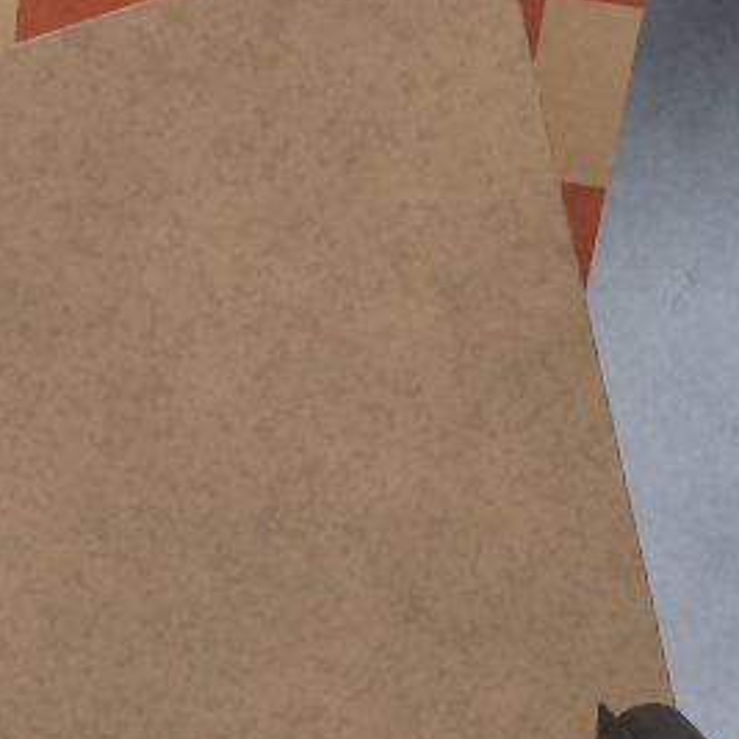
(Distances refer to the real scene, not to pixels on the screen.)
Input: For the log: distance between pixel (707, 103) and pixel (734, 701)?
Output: ~17.2 cm
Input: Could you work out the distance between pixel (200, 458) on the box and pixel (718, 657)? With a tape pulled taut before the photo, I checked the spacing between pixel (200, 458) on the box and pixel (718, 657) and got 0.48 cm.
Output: 0.48 cm can't be right. It looks like about 17.9 cm.
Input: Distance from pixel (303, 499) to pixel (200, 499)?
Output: Approximately 2.4 cm.
